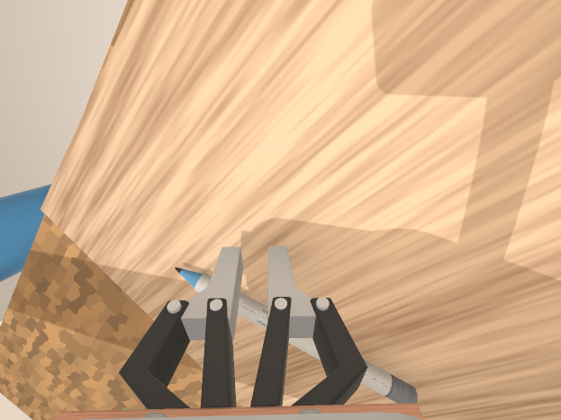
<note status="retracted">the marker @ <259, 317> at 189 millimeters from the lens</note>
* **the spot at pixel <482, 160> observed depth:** 90 millimeters.
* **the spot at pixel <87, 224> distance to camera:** 165 millimeters.
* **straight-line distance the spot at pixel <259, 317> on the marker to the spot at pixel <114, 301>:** 131 millimeters.
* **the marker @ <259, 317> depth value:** 137 millimeters.
